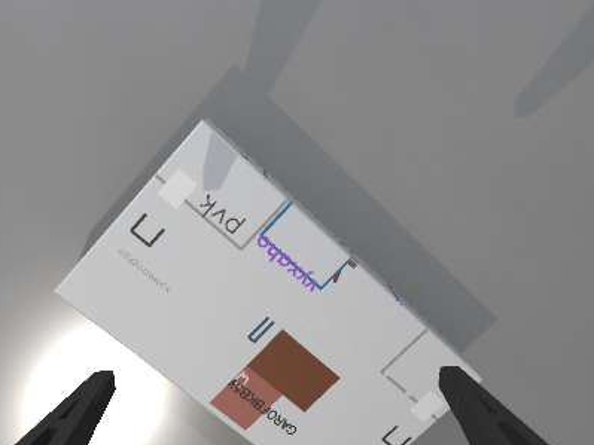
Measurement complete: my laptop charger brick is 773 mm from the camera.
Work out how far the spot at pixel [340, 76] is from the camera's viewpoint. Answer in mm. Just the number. 211
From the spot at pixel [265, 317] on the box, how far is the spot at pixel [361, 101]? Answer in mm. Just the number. 93
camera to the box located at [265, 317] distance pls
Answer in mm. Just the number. 203
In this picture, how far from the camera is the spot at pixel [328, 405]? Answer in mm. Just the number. 214
